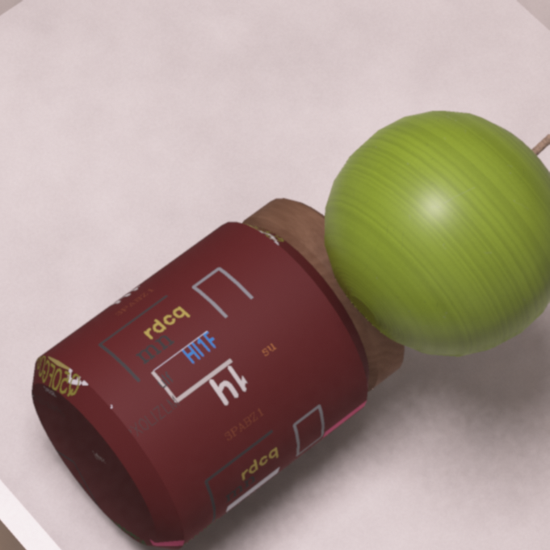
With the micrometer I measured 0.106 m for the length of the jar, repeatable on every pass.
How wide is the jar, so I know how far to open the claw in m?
around 0.072 m

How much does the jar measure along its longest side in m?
0.106 m

